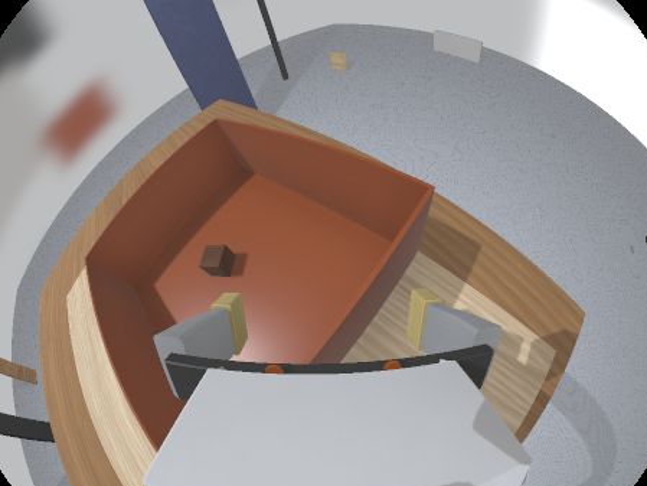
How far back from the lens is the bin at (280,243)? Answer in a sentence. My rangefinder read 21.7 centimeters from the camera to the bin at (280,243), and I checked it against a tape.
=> The range from the camera to the bin at (280,243) is 21.7 centimeters.
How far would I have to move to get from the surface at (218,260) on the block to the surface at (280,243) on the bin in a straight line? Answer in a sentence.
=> In the real scene, the surface at (218,260) on the block and the surface at (280,243) on the bin are separated by 5.8 centimeters, point to point.
